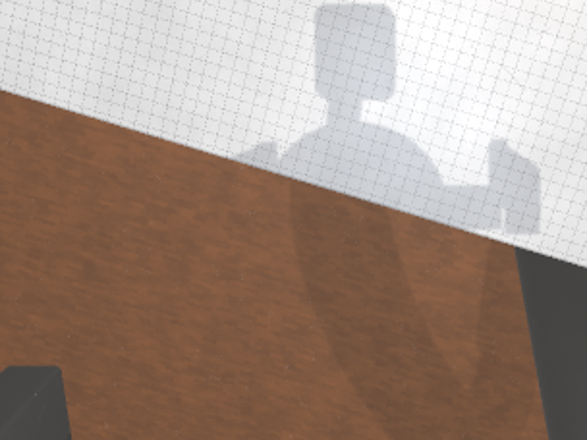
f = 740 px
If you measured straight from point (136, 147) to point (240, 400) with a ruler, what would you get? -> 563 mm.
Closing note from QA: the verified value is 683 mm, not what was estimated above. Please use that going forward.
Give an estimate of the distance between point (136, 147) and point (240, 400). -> 683 mm.
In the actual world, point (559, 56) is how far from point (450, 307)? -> 1320 mm.
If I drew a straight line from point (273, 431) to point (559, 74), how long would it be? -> 1627 mm.
